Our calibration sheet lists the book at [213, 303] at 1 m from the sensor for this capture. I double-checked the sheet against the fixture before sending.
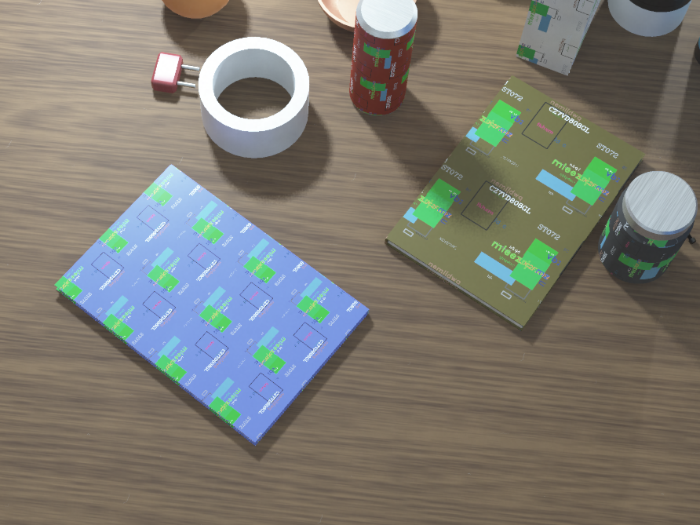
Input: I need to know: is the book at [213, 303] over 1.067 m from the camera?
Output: No.
